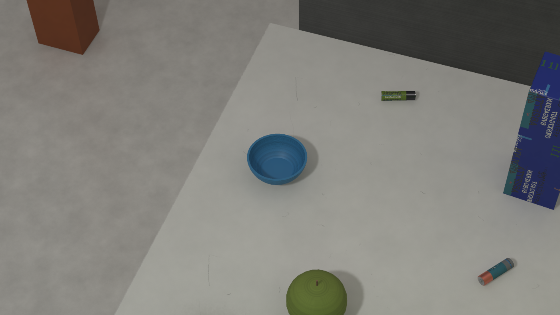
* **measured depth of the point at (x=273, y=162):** 1.45 metres.
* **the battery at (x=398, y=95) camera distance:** 1.51 metres.
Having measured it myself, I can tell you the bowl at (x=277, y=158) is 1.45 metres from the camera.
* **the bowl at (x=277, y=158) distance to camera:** 1.45 metres.
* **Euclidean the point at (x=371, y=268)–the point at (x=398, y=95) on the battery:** 0.3 metres.
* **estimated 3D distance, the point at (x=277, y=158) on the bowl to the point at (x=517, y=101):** 0.37 metres.
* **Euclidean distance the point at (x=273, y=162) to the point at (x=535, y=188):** 0.36 metres.
